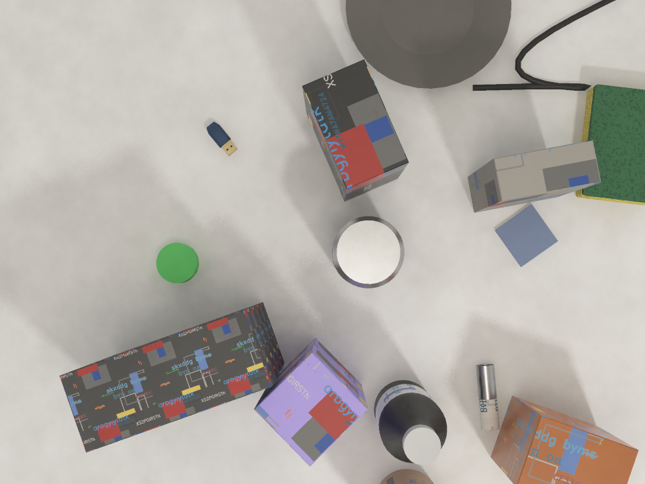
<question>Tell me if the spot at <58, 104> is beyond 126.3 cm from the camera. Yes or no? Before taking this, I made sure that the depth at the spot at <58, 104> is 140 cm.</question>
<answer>yes</answer>
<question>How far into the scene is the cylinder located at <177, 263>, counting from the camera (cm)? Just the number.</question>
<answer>136.7</answer>
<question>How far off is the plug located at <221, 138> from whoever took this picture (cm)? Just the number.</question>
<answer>138.4</answer>
